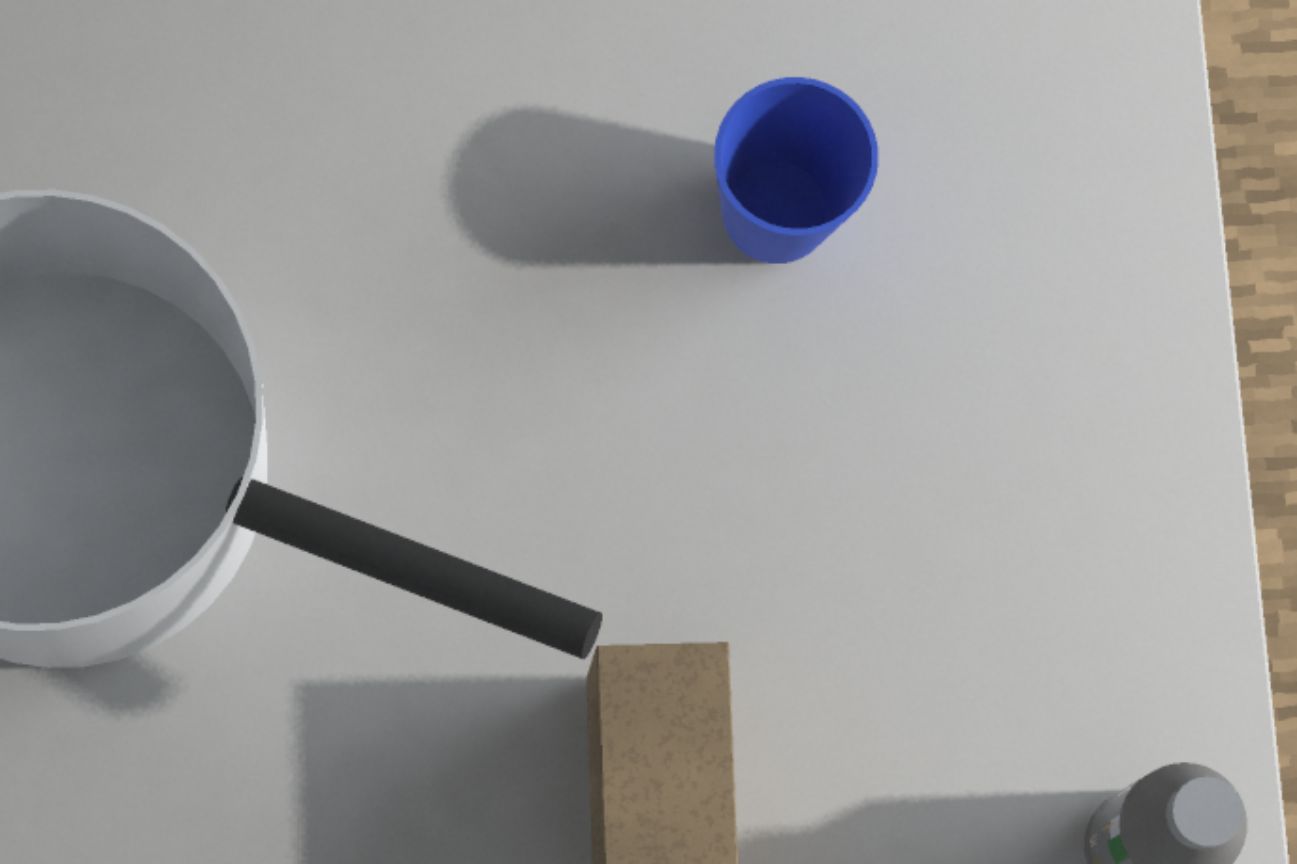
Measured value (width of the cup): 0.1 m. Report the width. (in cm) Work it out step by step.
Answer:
True span = 10.0 cm (from the question)
No estimate is needed, so the answer is 10.0 cm.
